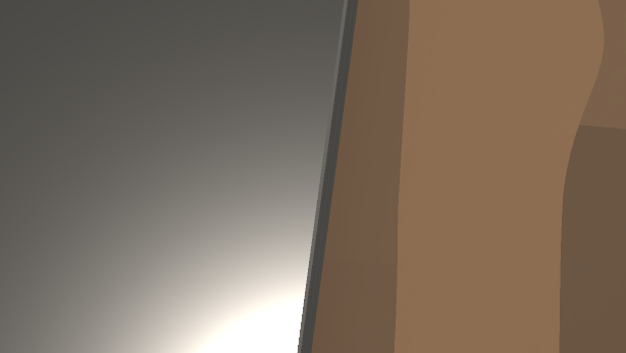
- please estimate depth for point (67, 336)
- That's 58.5 cm.
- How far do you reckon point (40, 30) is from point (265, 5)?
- About 3.2 cm, straight-line.
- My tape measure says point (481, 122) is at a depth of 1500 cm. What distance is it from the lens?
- It looks closer to 60.1 cm, so I'd double-check that 1500 cm.
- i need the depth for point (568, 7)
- Somewhere near 60.5 cm.
